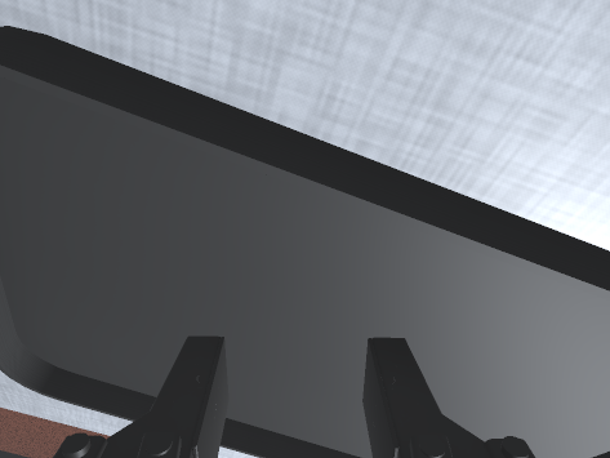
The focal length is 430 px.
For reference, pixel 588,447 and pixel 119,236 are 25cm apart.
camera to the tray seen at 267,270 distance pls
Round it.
16cm
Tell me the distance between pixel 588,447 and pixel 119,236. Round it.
25cm
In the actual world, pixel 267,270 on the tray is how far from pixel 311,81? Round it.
8cm
